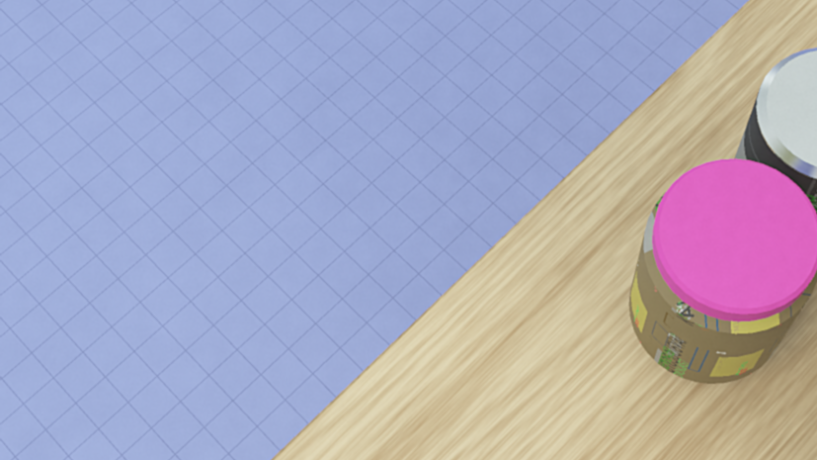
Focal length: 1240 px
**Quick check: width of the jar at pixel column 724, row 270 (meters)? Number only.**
0.081

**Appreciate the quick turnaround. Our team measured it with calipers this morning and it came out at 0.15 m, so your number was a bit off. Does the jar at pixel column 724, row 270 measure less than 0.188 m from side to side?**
Yes

